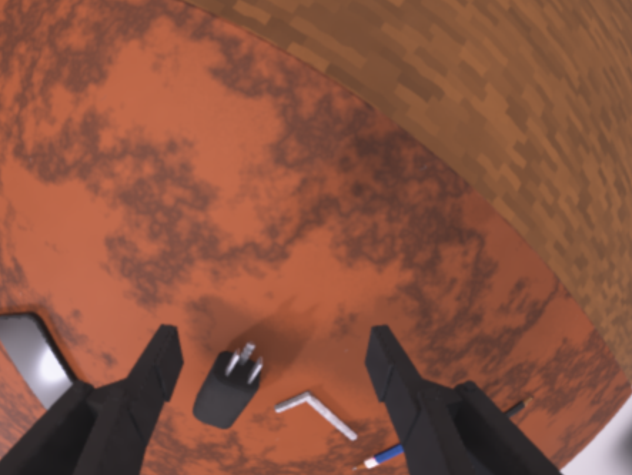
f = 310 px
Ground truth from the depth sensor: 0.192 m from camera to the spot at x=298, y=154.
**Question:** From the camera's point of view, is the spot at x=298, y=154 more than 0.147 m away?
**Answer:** yes

